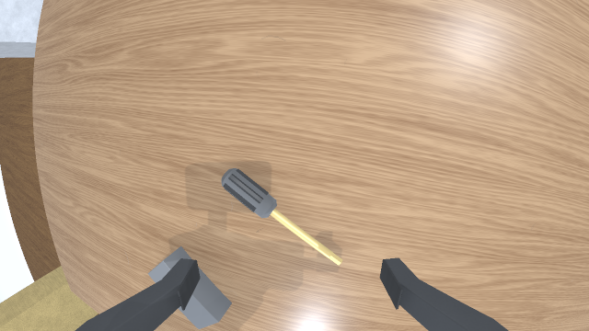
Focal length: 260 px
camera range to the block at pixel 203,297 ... 8.3 inches
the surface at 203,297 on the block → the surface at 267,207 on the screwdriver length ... 4.6 inches
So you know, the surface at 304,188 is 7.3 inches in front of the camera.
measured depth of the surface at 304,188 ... 7.3 inches
